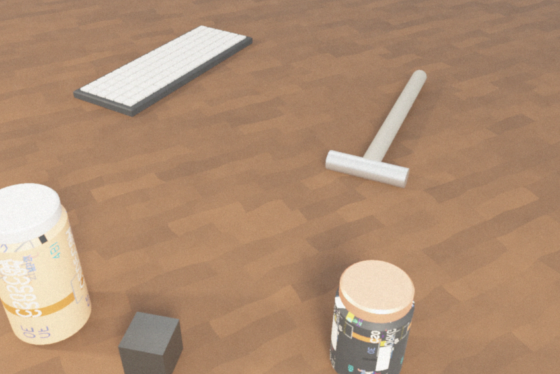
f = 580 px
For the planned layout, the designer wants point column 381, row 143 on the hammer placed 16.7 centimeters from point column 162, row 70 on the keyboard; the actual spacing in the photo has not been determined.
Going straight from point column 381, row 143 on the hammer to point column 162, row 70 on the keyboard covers 43.6 centimeters.
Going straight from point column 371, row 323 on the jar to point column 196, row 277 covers 23.6 centimeters.
